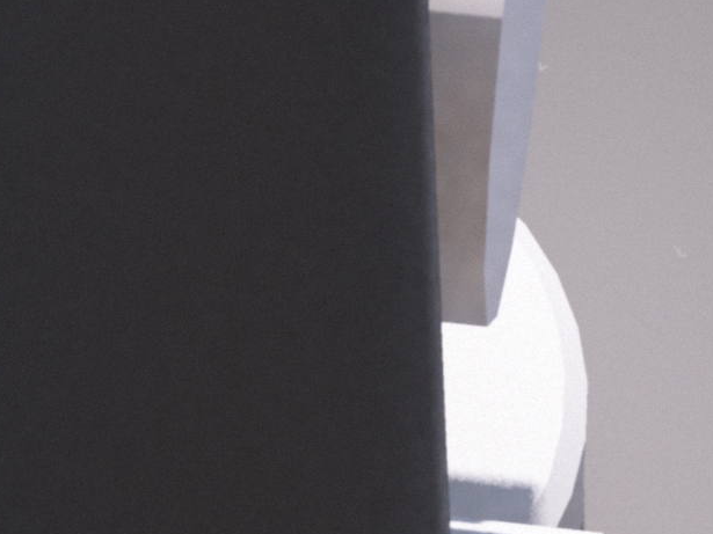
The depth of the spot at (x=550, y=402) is 42 inches.
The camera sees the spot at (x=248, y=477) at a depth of 34 inches.
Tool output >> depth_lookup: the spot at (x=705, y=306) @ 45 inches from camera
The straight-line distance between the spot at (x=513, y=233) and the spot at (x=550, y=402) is 3 inches.
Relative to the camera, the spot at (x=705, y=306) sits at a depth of 45 inches.
